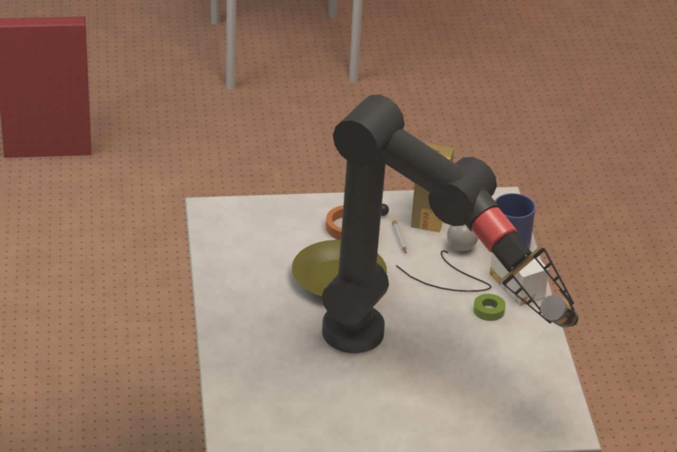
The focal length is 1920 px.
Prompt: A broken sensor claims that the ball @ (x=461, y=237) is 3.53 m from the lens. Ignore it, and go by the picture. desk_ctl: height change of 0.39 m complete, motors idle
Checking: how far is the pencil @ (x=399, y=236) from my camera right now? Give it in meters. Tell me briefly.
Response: Seen from the camera, the pencil @ (x=399, y=236) lies at a depth of 4.07 m.

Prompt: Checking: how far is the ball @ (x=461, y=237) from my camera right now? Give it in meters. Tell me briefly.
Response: The camera is separated from the ball @ (x=461, y=237) by 4.01 m.

